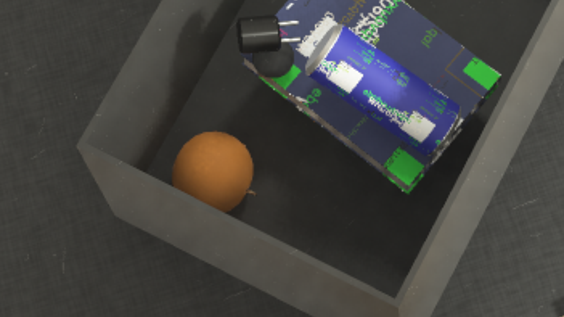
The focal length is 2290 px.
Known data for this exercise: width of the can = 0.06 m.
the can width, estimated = 0.06 m.
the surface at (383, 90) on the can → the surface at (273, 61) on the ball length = 0.13 m.
